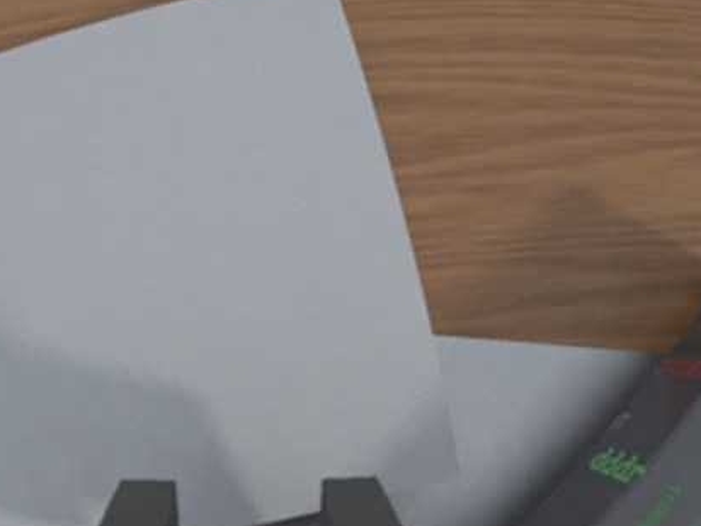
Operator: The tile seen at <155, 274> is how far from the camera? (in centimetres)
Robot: Around 11.1 centimetres
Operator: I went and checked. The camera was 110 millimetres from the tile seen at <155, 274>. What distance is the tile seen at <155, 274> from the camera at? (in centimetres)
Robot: 11 centimetres
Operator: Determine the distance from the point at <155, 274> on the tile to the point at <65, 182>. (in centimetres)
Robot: Around 2.5 centimetres
